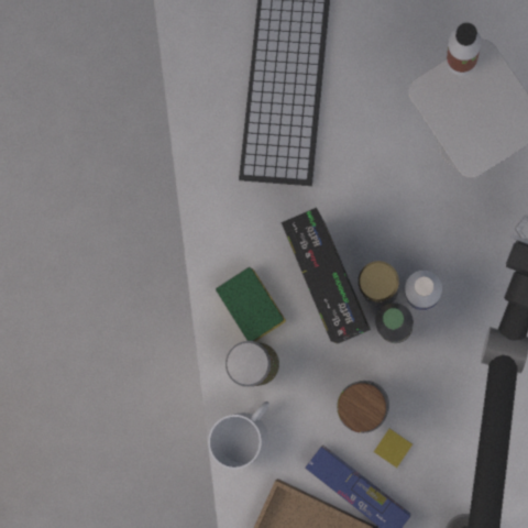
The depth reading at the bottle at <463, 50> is 1.3 m.
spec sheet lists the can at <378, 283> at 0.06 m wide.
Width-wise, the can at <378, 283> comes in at 0.06 m.
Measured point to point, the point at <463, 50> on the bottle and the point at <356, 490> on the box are 0.67 m apart.
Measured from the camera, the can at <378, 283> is 1.34 m away.
